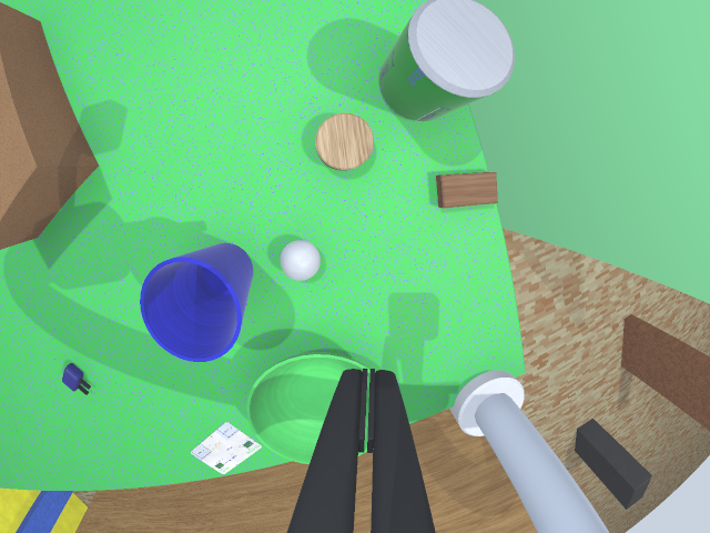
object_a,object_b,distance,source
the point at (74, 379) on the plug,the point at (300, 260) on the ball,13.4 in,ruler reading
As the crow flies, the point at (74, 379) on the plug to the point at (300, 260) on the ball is 13.4 in.
